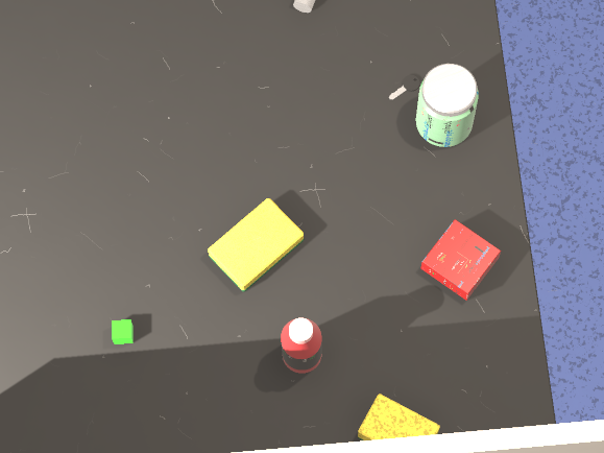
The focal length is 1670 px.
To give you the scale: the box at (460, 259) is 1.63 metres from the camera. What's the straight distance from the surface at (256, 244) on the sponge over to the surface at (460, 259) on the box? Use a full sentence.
The surface at (256, 244) on the sponge and the surface at (460, 259) on the box are 0.2 metres apart.
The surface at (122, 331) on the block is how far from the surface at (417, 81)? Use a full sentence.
The 3D distance between the surface at (122, 331) on the block and the surface at (417, 81) comes to 0.4 metres.
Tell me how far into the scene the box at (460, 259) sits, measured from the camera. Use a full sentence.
The z-distance from the camera to the box at (460, 259) is 1.63 metres.
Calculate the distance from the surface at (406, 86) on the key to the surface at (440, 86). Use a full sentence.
Measured in 3D, the distance from the surface at (406, 86) on the key to the surface at (440, 86) is 0.09 metres.
